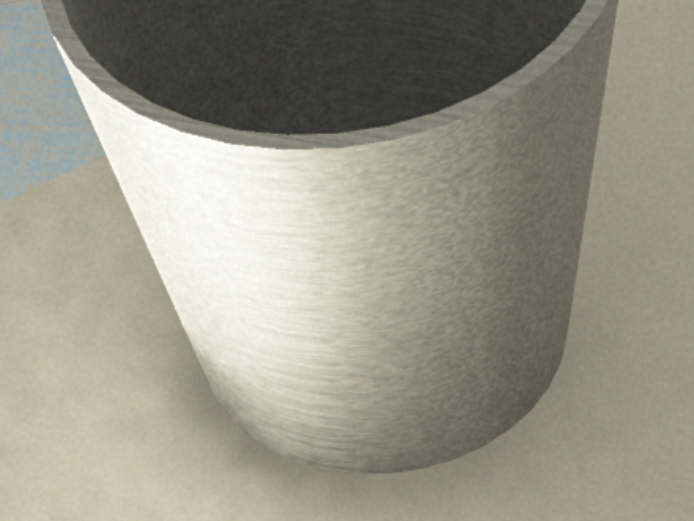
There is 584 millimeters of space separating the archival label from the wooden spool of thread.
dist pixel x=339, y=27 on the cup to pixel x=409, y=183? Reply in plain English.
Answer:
Roughly 86 millimeters.
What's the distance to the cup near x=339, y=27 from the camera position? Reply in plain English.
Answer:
It's about 552 millimeters away.
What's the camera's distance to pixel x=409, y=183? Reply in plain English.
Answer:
Somewhere near 471 millimeters.
